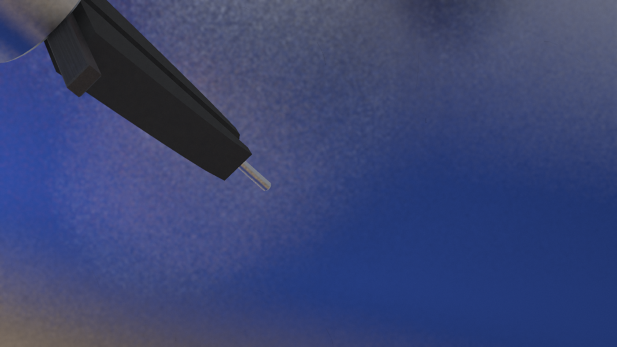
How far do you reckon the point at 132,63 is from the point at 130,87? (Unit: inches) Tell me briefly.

The straight-line distance between the point at 132,63 and the point at 130,87 is 0.4 inches.

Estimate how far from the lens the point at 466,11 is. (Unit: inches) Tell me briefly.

Measured from the camera, the point at 466,11 is 21.1 inches away.

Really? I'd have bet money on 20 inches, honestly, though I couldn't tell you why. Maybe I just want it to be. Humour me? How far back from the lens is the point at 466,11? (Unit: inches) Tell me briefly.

In camera coordinates, the point at 466,11 has a depth of 21.1 inches.

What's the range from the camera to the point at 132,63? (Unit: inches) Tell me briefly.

The distance between the lens and the point at 132,63 is 15.9 inches.

